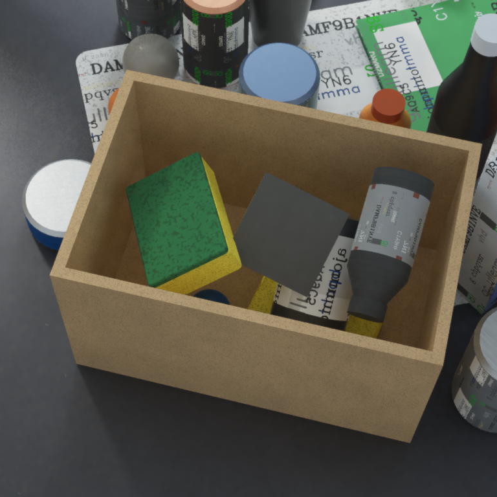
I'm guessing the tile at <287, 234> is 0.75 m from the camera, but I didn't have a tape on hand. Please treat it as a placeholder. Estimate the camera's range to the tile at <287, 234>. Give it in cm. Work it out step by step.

Physical size: about 7.5 cm
Endpoints: (244, 213), (328, 255)
Size in pixels = sqrt((328 - 244)^2 + (255 - 213)^2) = 94 px
Focal length: about 1130 px
Depth = focal length * physical size / size in pixels = 1130 * 7.5 / 94 = 90.2 cm
